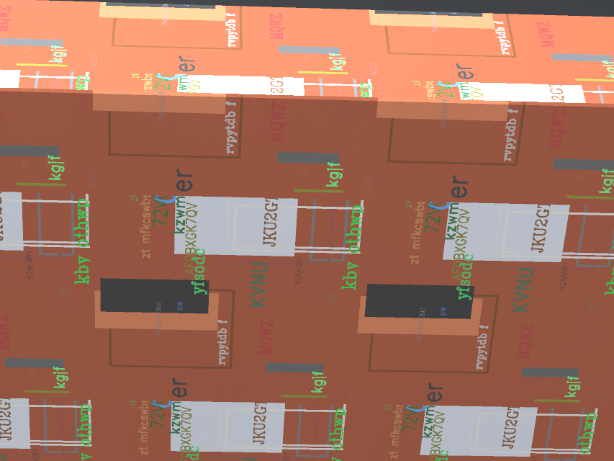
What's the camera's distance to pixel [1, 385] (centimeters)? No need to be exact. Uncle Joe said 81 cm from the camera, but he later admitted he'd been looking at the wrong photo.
73 cm
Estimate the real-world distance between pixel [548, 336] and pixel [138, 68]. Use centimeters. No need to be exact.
17 cm
